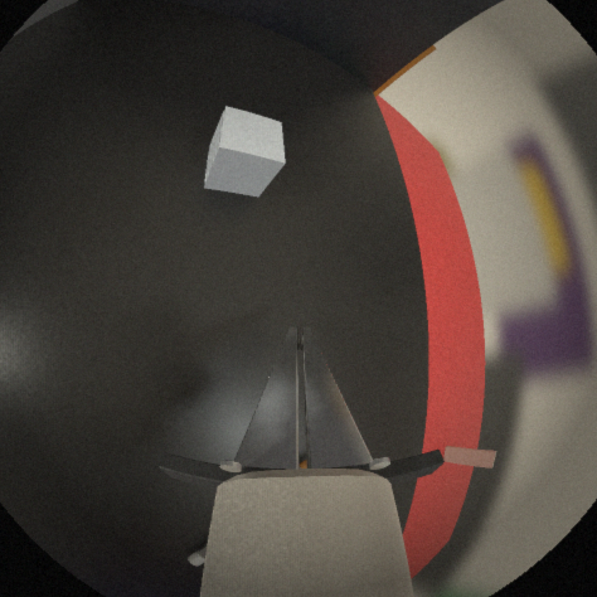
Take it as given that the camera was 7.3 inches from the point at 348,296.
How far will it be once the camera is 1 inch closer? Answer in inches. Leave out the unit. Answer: 6.3
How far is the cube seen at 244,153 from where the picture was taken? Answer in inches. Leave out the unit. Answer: 4.3
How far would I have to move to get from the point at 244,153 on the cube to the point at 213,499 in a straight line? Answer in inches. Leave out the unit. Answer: 8.3
